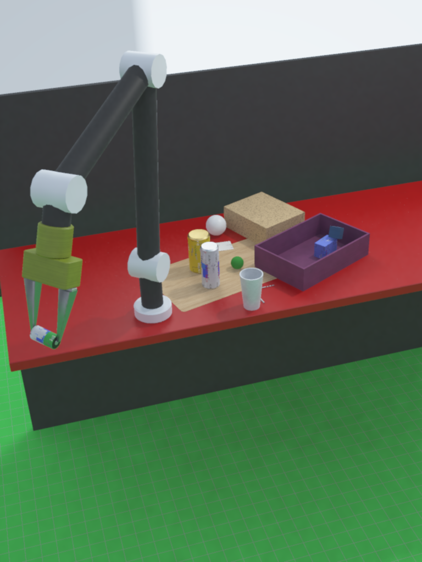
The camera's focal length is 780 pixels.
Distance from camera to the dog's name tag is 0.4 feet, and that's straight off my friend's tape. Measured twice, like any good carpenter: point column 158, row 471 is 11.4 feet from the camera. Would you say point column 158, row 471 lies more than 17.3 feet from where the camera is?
No.
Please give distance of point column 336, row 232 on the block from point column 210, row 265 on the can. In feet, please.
1.7 feet.
